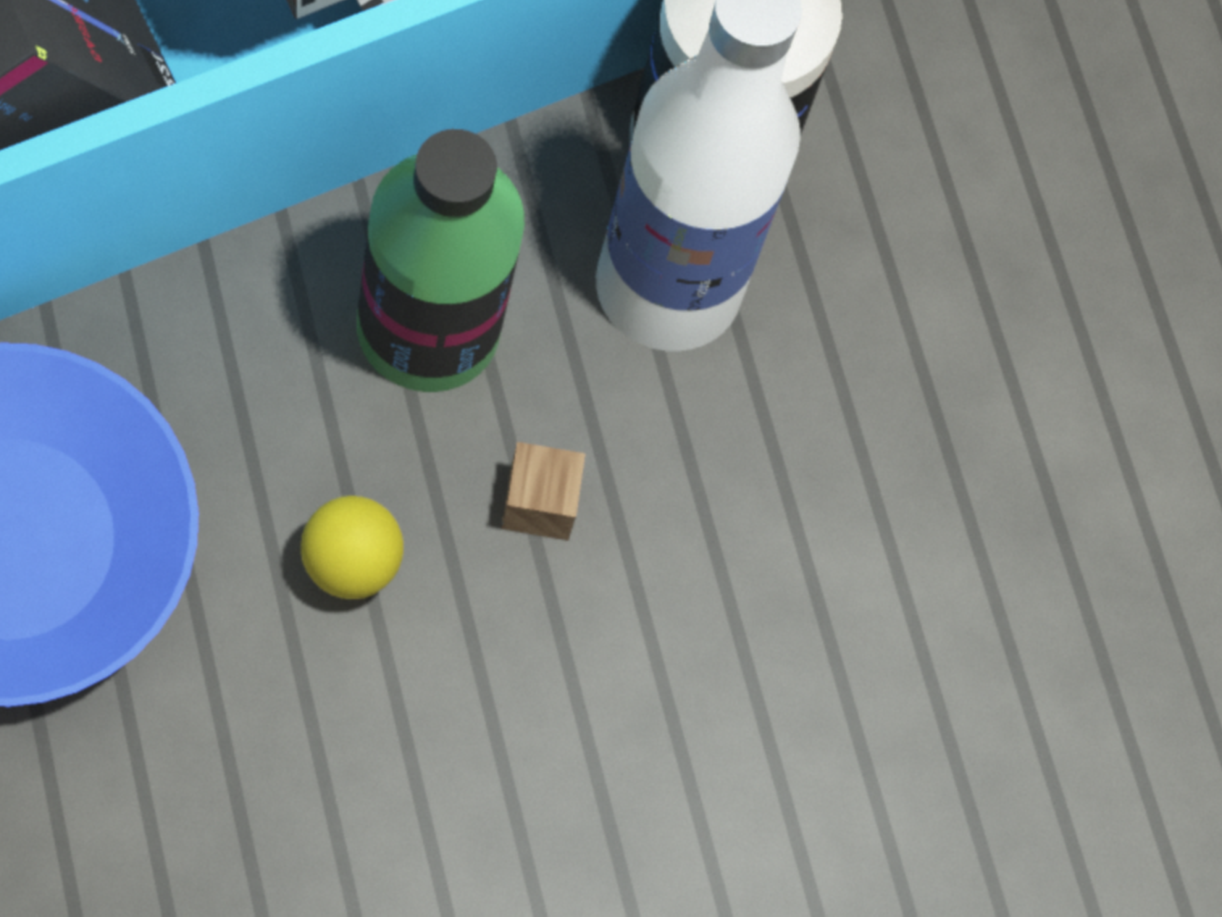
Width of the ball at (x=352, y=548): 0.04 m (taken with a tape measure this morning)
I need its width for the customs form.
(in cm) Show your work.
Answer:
Actual size = 4.0 cm (given)
No estimate is needed, so the answer is 4.0 cm.
